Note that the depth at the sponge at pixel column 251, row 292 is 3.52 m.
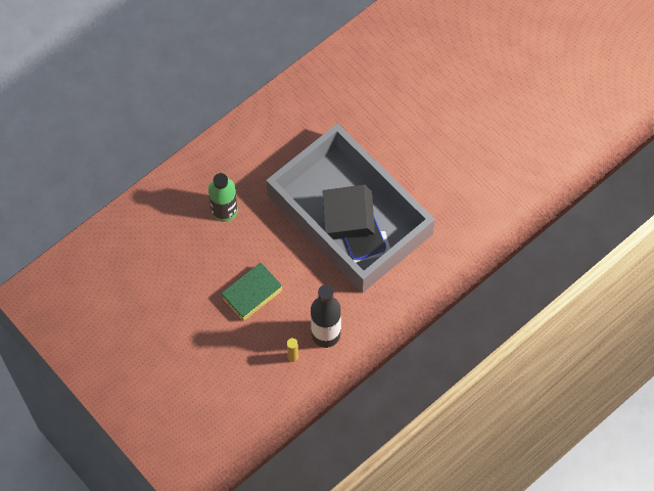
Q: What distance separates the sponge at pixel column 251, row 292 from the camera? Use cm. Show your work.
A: Depth: about 352.0 cm (from the question)
So the depth is 352.0 cm.
